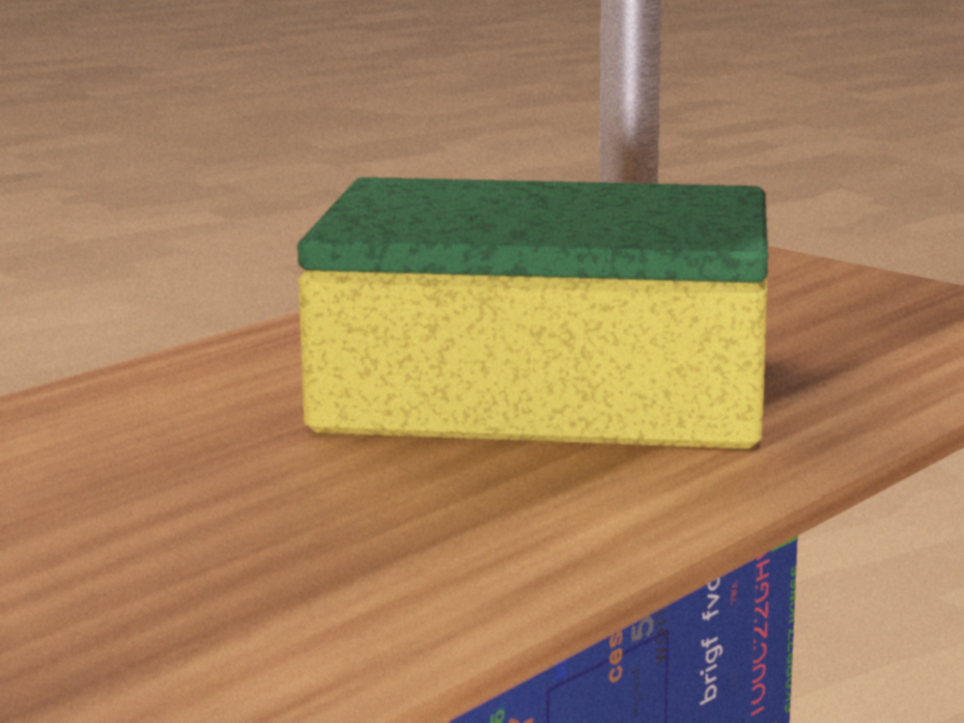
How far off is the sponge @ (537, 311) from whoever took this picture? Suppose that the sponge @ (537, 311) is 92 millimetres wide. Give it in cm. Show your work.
Actual span = 9.2 cm (your figure)
Edges: (299, 306), (764, 317)
Span in the image = √((764 - 299)² + (317 - 306)²) = 465 px
Focal length ≈ 1870 px
Depth = focal length · actual span / span in the image = 1870 · 9.2 / 465 = 37.0 cm
